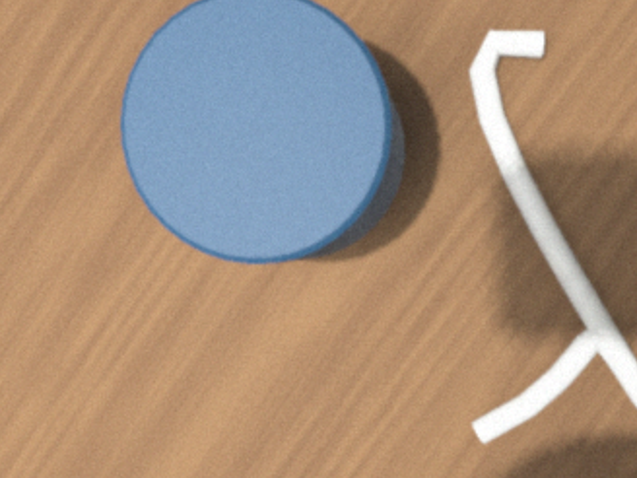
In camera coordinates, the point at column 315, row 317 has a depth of 0.217 m.
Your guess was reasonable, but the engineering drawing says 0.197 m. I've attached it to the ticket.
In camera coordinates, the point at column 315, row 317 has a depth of 0.197 m.
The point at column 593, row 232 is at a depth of 0.188 m.
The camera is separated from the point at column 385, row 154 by 0.152 m.
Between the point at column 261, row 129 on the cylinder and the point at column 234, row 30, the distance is 0.017 m.
